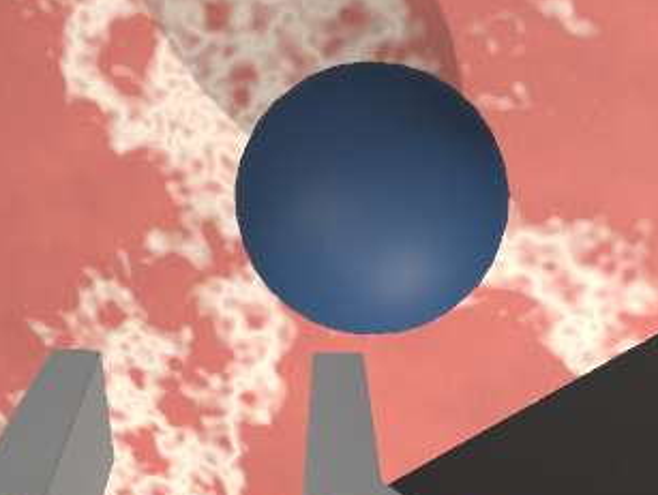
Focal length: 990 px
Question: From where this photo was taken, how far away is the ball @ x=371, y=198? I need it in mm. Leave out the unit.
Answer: 210

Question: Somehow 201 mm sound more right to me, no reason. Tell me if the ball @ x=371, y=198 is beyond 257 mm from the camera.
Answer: no

